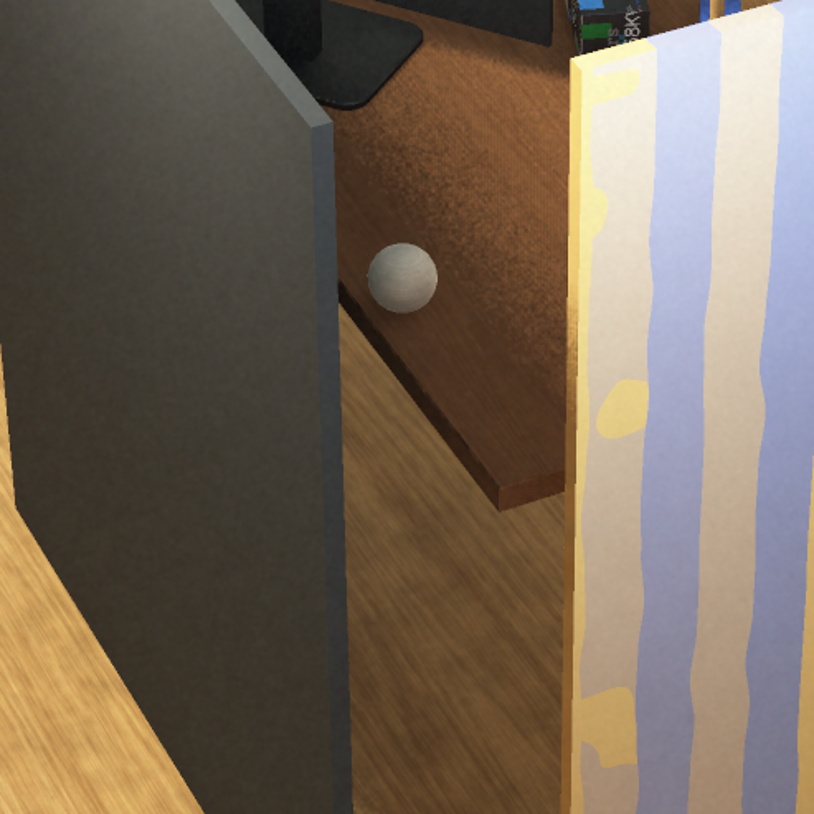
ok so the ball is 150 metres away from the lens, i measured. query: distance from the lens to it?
I think there's been a mix-up: it looks like 3.86 metres, not 150 metres.
